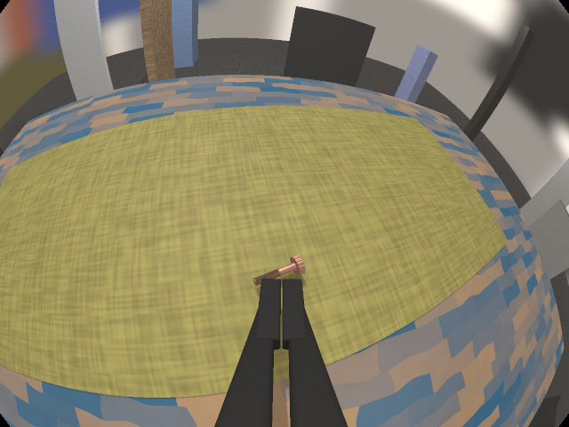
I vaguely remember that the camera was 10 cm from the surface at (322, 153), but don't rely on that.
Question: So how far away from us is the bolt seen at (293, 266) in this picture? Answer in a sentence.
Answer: The camera is 12.1 cm from the bolt seen at (293, 266).

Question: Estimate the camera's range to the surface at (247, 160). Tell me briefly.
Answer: Close to 17.5 cm.

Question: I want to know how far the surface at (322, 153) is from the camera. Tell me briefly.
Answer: Roughly 19.6 cm from the viewpoint.

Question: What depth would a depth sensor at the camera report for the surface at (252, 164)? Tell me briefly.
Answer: About 17.4 cm.

